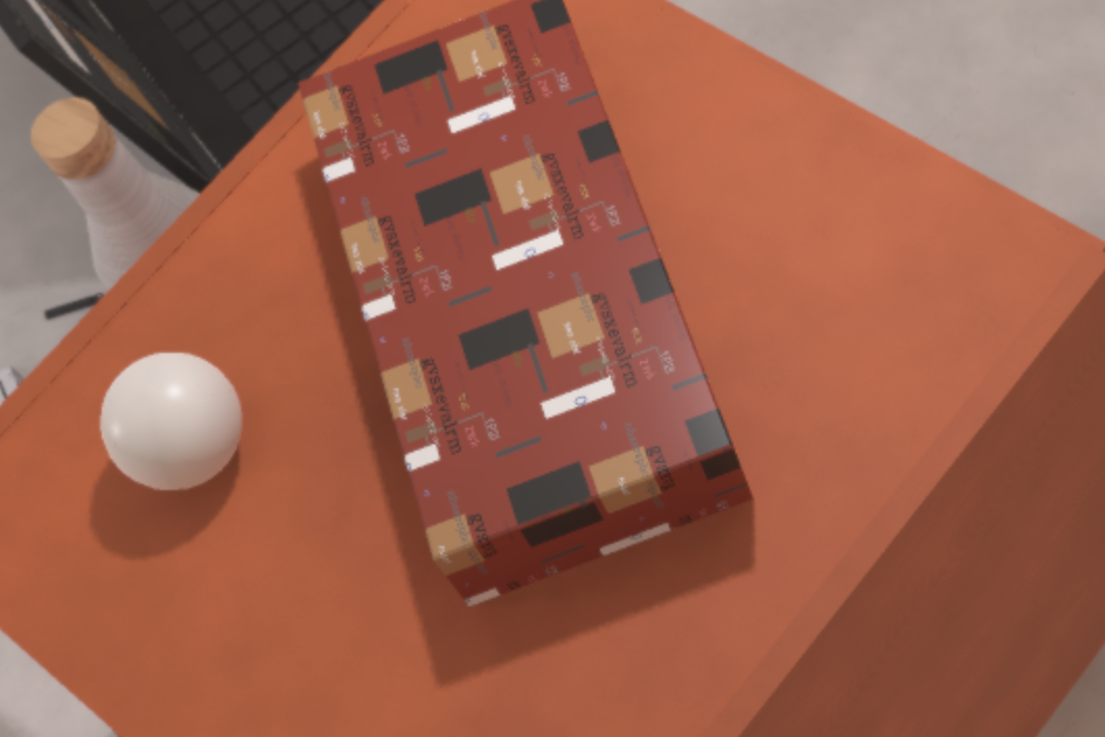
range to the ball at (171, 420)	62.1 centimetres
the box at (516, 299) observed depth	61.8 centimetres
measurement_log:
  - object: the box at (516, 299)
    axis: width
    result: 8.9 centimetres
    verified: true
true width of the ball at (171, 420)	4.2 centimetres
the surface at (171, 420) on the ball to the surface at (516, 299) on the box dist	10.9 centimetres
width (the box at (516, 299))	8.9 centimetres
